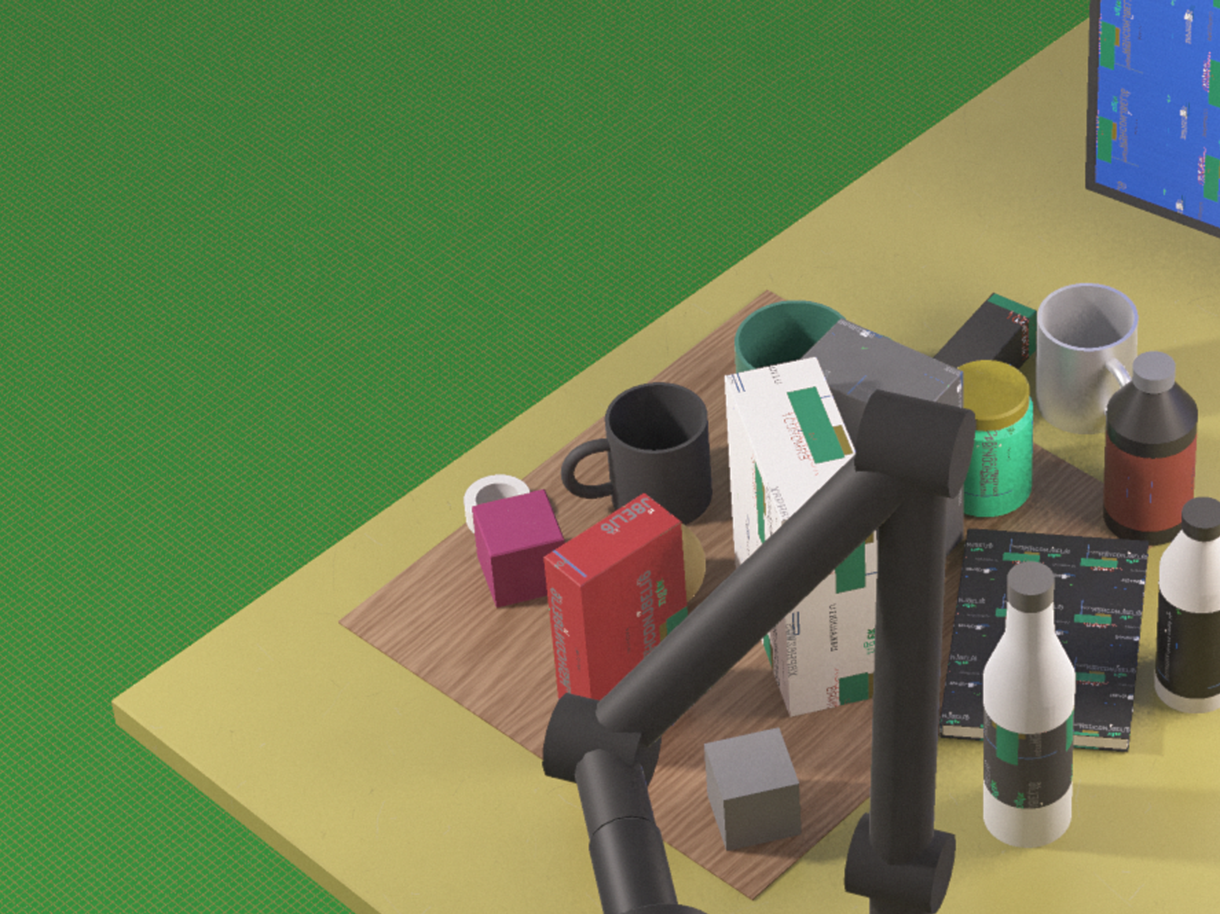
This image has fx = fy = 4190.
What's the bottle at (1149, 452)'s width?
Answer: around 0.06 m
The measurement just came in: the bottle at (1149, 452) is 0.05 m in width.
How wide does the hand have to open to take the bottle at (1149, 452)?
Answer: 0.05 m
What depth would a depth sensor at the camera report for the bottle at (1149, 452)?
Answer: around 2.3 m
